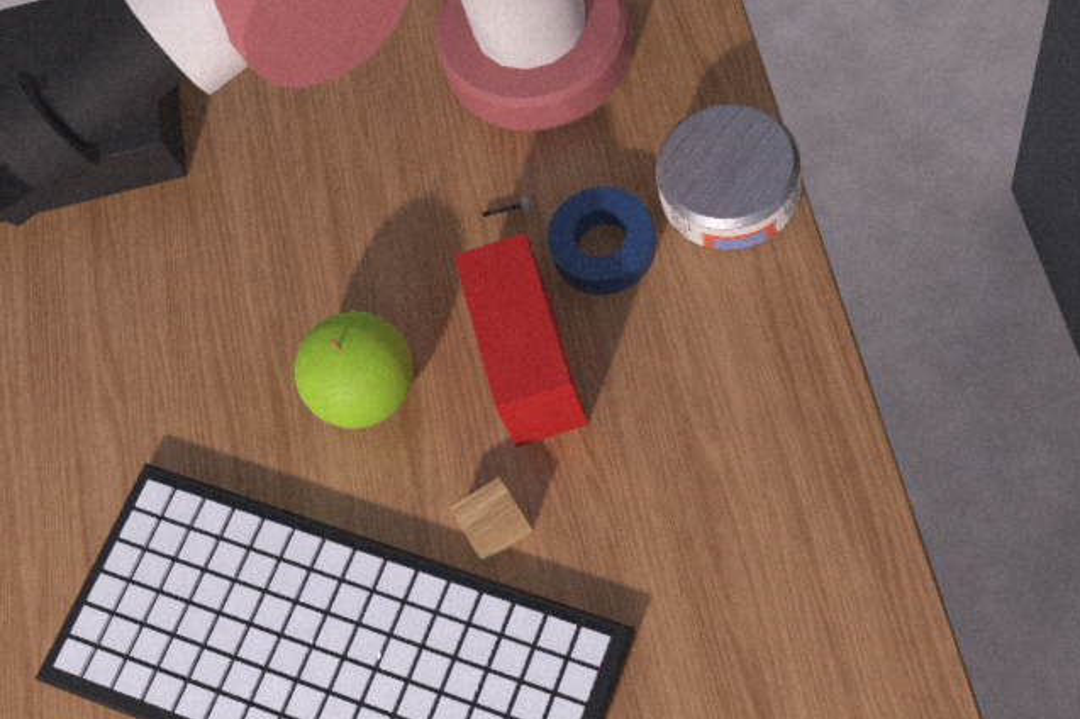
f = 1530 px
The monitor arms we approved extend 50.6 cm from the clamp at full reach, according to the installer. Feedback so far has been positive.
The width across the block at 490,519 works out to 3.1 cm.
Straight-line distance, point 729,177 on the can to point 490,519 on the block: 24 cm.
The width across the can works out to 8.4 cm.
